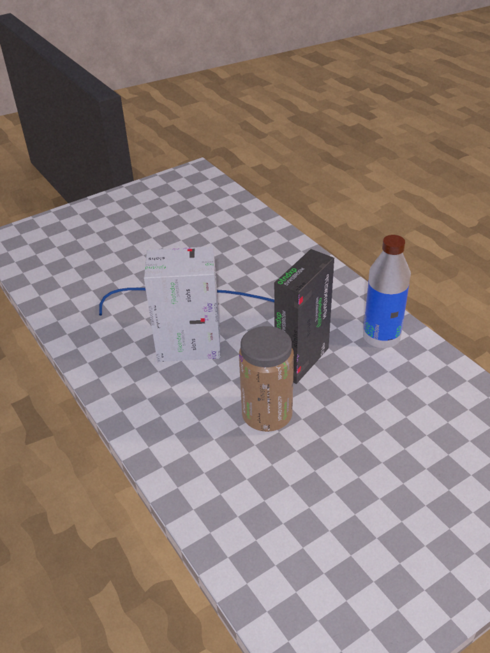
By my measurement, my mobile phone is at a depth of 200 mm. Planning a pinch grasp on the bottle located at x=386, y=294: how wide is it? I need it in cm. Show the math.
Distance ≈ 100.9 cm
Opposite edges: (367, 288), (407, 294)
Size in pixels = √((407 − 367)² + (294 − 288)²) = 40 px
Focal length ≈ 710 px
Physical size = distance × size in pixels ÷ focal length = 100.9 × 40 ÷ 710 = 5.7 cm
